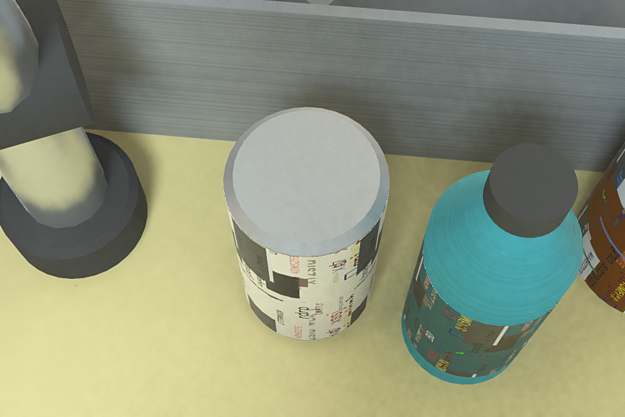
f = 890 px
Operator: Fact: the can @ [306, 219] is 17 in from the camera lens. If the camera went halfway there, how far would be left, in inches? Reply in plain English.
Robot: Going by the figure you gave, it's 8.5 in.
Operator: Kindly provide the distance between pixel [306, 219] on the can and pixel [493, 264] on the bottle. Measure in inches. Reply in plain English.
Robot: Straight line: 3.6 in.
